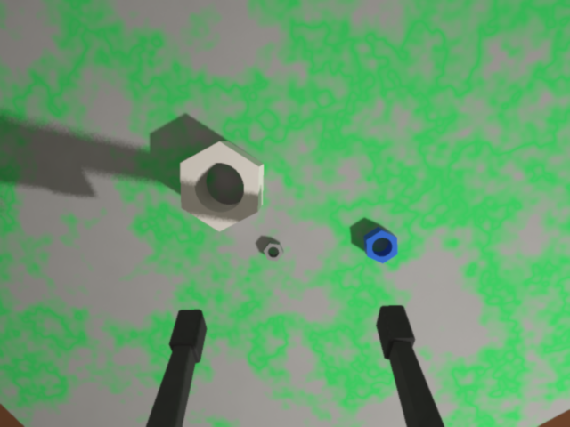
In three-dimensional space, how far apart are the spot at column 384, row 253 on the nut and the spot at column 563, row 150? 0.104 meters.
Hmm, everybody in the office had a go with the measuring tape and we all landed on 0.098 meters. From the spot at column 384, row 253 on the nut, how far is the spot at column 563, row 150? 0.098 meters.
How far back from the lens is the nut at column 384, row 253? 0.174 meters.
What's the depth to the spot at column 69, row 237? 0.185 meters.
